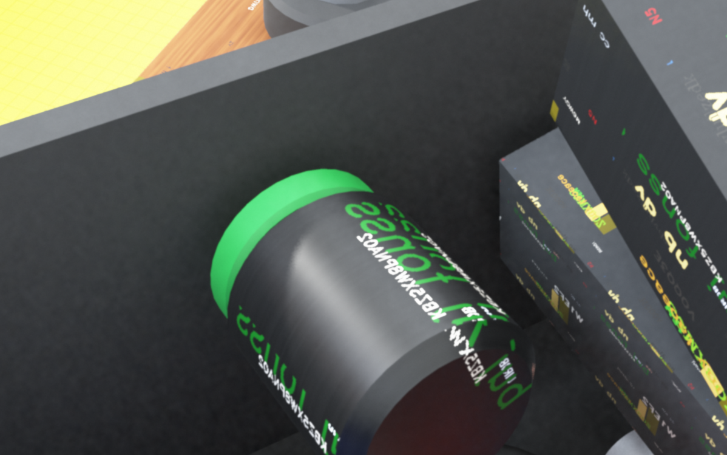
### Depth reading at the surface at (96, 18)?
Maybe 2.174 m.

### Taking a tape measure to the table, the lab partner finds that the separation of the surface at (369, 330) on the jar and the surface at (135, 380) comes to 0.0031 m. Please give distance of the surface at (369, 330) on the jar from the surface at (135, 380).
0.0031 m can't be right. It looks like about 0.149 m.

